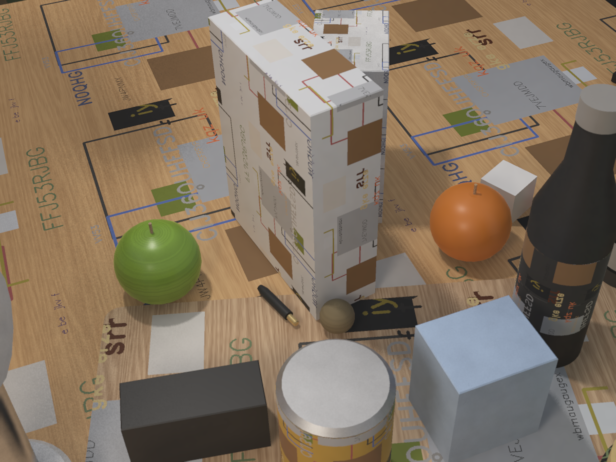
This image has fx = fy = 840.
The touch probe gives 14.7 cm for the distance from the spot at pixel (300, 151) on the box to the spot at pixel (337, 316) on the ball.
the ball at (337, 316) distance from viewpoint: 66.6 cm
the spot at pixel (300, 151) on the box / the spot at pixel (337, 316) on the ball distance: 14.7 cm
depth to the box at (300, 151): 59.1 cm
